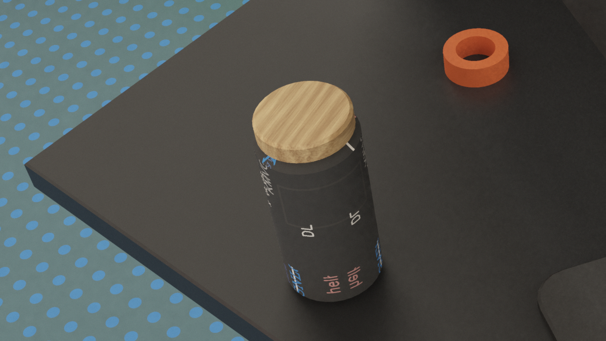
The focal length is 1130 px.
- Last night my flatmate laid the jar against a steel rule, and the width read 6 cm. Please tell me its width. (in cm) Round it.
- 6 cm
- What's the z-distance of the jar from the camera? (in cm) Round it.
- 63 cm
